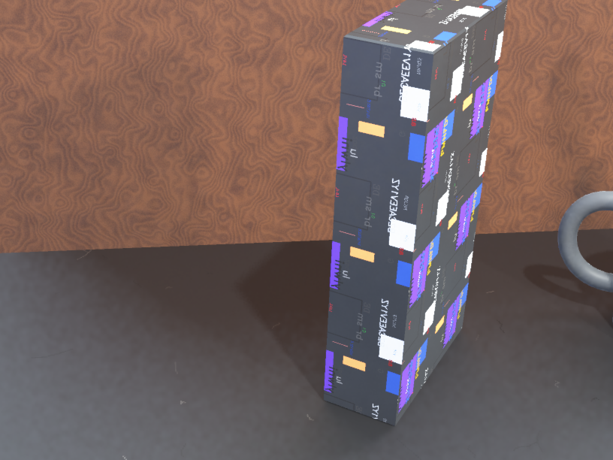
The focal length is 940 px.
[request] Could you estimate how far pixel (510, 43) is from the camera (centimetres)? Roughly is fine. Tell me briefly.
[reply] Roughly 63 centimetres.
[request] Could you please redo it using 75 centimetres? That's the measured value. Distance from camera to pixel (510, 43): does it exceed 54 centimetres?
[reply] yes
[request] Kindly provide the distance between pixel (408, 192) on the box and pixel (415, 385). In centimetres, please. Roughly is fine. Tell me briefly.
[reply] Straight line: 13 centimetres.
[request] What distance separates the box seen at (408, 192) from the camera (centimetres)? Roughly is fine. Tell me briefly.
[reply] 44 centimetres from the camera.
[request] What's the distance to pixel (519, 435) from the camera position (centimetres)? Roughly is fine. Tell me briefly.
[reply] 50 centimetres from the camera.
